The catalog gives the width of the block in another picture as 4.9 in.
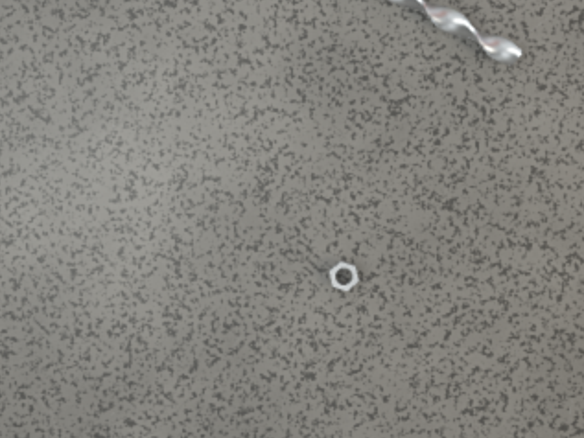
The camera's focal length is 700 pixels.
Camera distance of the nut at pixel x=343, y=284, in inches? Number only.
14
